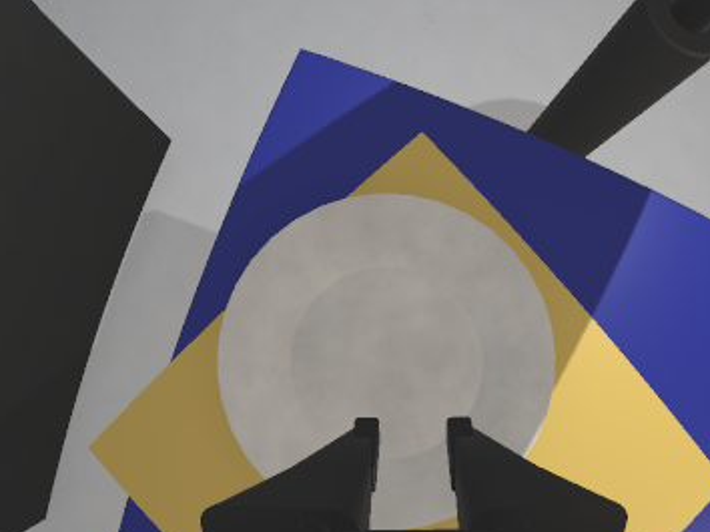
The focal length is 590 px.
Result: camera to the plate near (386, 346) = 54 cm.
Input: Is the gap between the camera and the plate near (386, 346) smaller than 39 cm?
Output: no
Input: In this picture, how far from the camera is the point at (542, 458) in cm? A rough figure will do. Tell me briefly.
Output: The camera depth at the point at (542, 458) is 53 cm.
